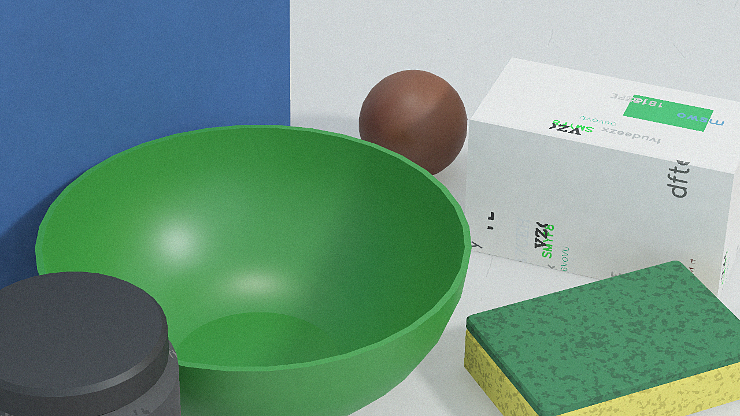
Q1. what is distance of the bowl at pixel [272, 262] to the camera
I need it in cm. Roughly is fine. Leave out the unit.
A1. 96

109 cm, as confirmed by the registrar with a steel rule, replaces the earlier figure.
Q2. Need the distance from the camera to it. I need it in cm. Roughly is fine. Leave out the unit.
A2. 109

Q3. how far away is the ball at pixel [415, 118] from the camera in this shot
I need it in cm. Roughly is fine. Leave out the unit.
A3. 115

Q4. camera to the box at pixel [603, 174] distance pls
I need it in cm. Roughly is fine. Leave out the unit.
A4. 107

